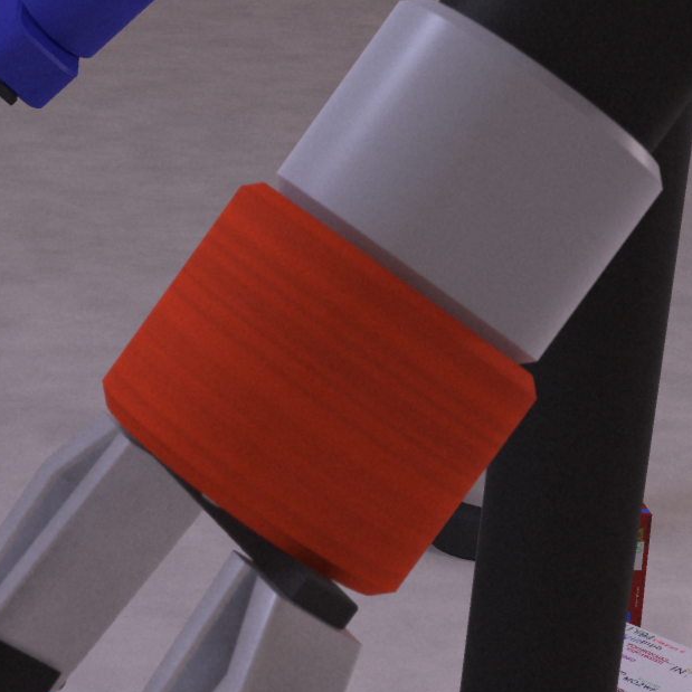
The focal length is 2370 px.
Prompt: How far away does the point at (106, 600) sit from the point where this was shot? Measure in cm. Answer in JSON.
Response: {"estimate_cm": 53.4}

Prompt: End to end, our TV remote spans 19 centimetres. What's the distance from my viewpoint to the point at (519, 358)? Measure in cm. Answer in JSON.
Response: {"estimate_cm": 48.9}

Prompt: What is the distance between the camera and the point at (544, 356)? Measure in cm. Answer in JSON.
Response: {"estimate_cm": 78.9}

